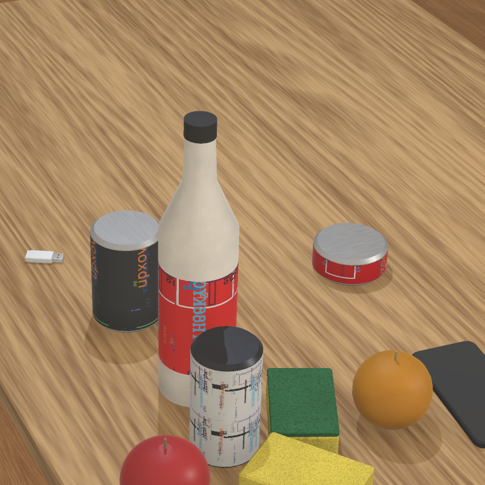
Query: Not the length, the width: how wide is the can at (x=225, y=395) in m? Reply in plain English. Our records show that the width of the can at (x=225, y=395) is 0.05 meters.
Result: From what you told me, 0.05 meters.
